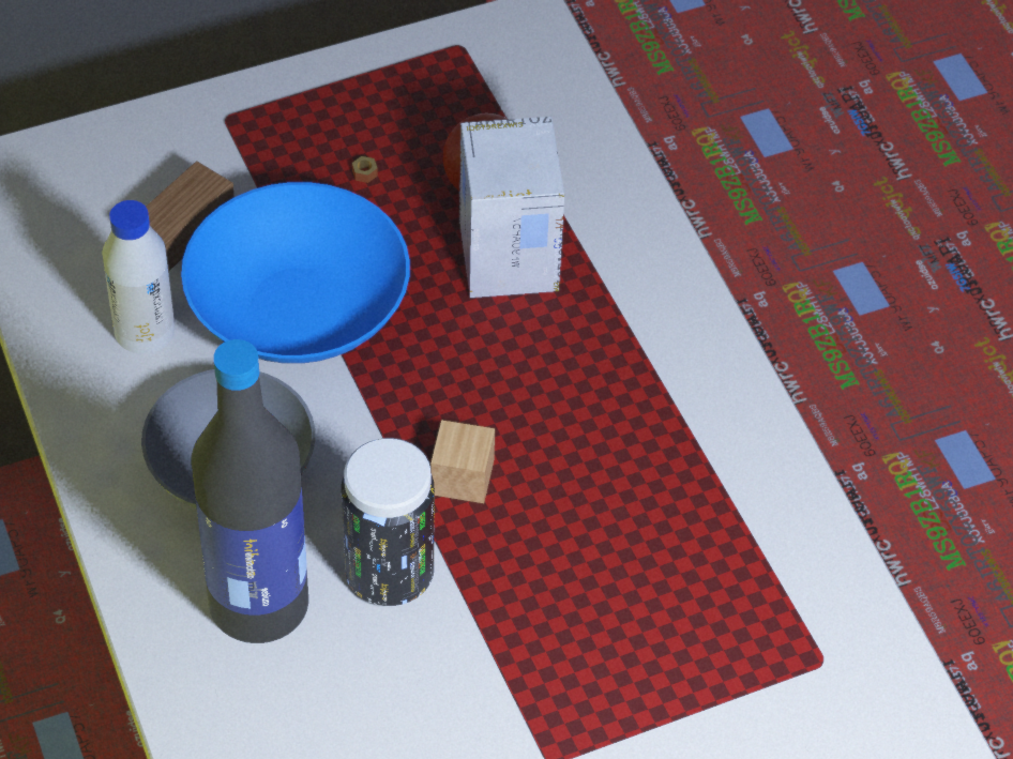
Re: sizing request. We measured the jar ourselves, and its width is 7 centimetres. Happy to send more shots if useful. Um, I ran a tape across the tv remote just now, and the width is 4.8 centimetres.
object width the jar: 7 centimetres
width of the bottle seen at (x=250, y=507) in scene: 8 centimetres
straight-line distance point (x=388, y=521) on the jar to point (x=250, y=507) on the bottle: 13 centimetres
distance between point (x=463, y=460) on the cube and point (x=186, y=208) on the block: 37 centimetres
